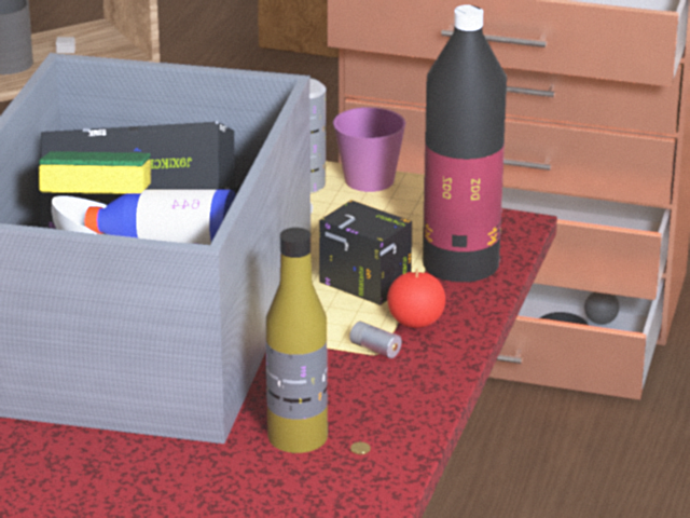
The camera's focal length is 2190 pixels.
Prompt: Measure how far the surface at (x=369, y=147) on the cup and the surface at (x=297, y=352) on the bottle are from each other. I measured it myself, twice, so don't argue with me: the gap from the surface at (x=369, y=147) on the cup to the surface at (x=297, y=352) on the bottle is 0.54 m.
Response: 0.54 m

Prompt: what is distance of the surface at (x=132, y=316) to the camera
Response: 2.12 m

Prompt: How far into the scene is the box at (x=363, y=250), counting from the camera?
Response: 2.38 m

